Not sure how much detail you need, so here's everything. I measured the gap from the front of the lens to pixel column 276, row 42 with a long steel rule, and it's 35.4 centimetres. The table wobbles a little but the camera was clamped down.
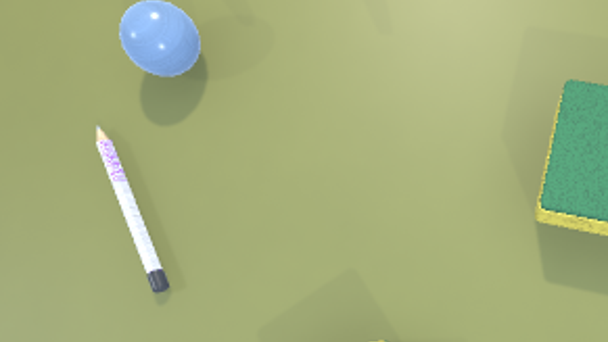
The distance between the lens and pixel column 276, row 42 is 35.4 centimetres.
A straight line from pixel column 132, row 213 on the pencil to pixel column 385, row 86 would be 17 centimetres long.
